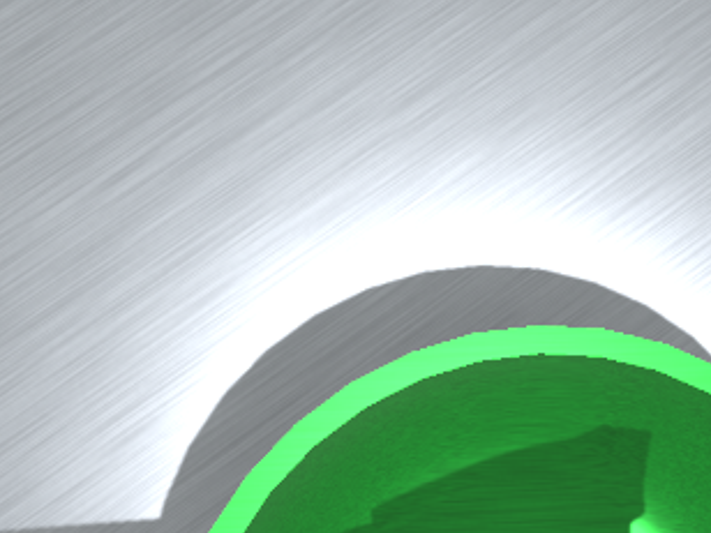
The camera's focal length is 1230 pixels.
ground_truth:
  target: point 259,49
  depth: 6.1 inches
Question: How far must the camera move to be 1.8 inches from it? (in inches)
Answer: 4.3

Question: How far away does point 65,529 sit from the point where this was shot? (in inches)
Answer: 6.1

